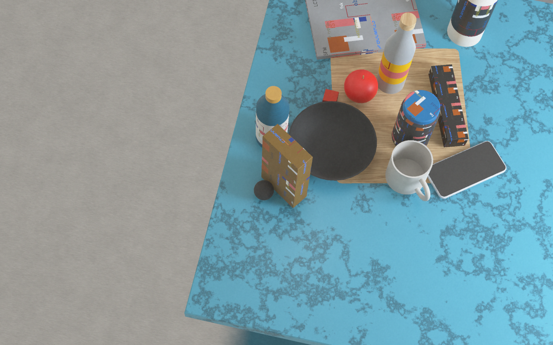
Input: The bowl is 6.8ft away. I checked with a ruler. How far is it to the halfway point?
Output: 3.4ft
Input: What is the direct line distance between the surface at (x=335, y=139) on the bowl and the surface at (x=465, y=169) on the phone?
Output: 1ft
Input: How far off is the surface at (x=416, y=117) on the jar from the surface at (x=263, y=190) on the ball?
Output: 1.3ft
